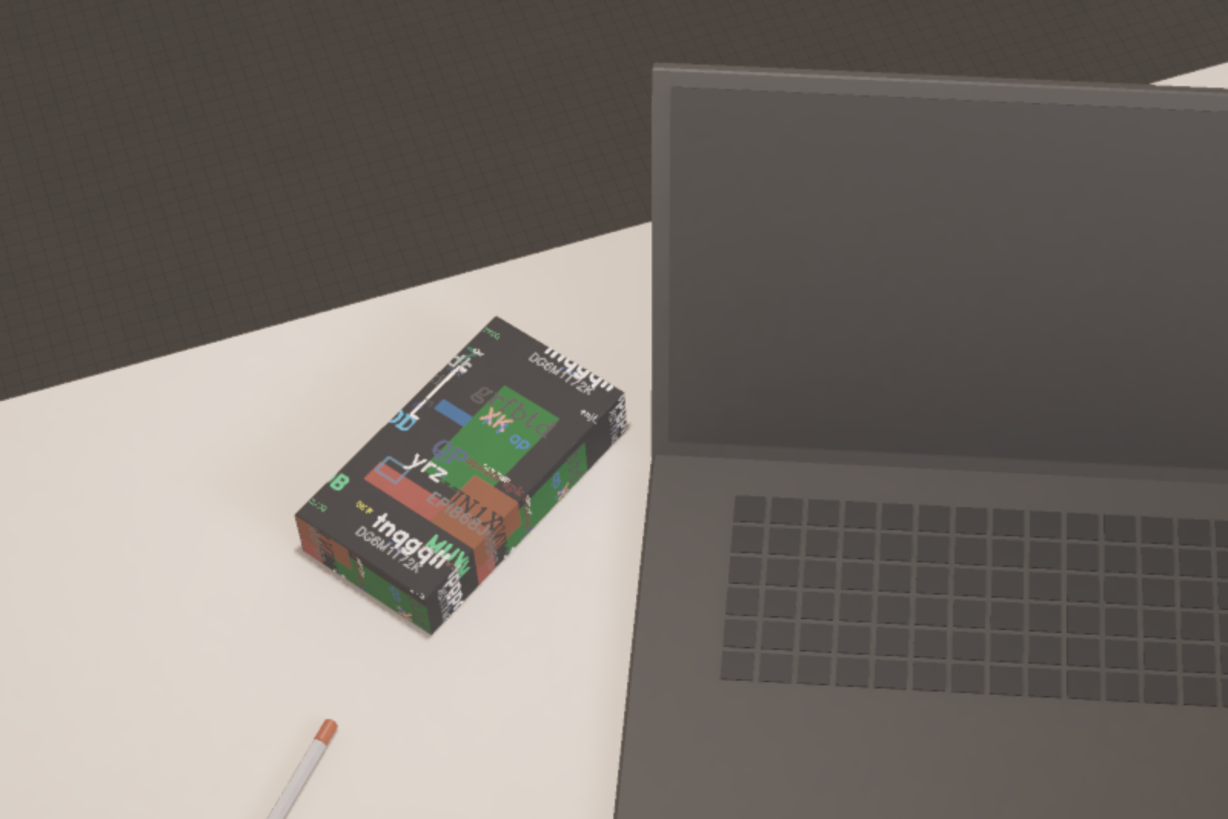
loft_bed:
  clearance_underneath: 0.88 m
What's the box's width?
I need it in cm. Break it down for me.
Depth ≈ 137.1 cm
Endpoints: (400, 410), (528, 532)
Apparent size = √((528 − 400)² + (532 − 410)²) = 177 px
Focal length ≈ 2660 px
True size = depth × apparent size ÷ focal length = 137.1 × 177 ÷ 2660 = 9.1 cm
